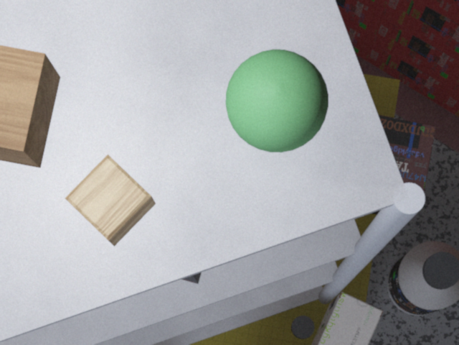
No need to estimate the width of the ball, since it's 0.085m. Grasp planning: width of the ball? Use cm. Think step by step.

Actual span ≈ 8.5 cm (as stated)
There's nothing to calculate: the width is 8.5 cm.
